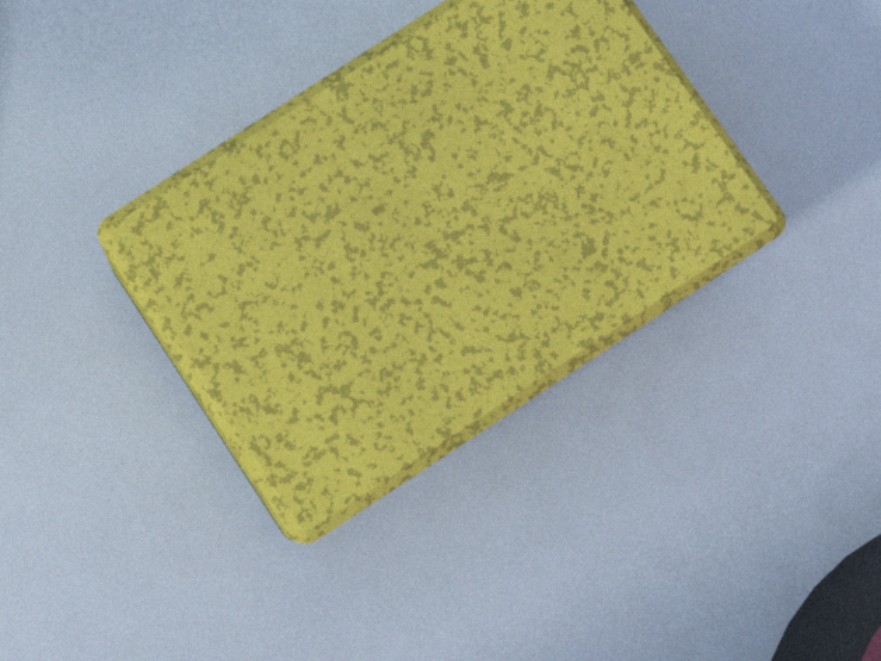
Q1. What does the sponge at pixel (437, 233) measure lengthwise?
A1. The longest visible dimension of the sponge at pixel (437, 233) is 9.1 cm.

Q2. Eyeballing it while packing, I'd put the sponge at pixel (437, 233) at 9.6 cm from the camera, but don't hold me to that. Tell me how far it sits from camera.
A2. Along the camera's viewing axis, the sponge at pixel (437, 233) is 28 cm out.

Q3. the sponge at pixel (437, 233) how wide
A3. Measured across, the sponge at pixel (437, 233) comes to 5.9 cm.

